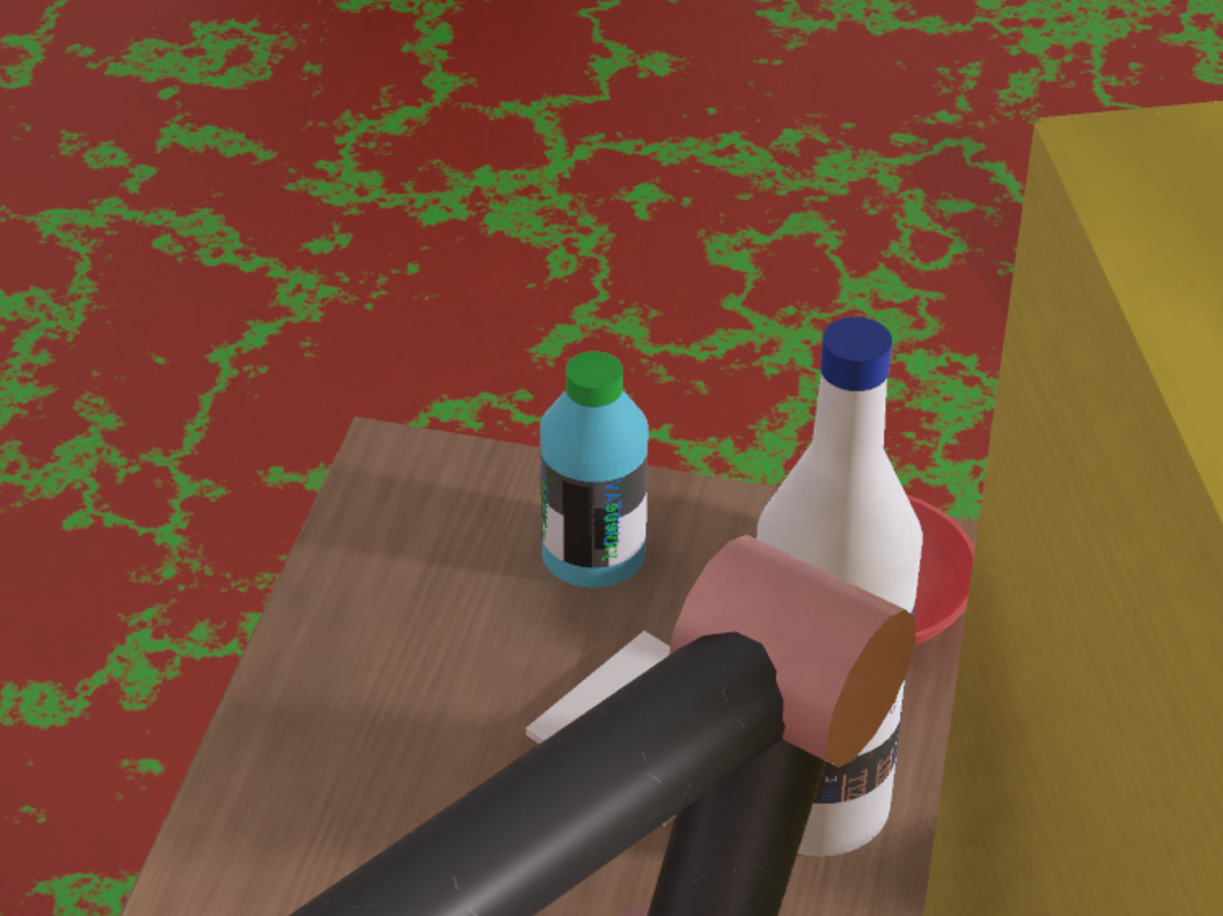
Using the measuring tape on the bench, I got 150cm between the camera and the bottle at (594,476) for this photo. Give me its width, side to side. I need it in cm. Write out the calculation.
Depth ~ 150.0 cm (from the question)
Edge pixels: (542, 469), (646, 469)
Span in the image = 646 - 542 = 104 px
Focal length ~ 2750 px
Real span = depth * span in the image / focal length = 150.0 * 104 / 2750 = 5.7 cm
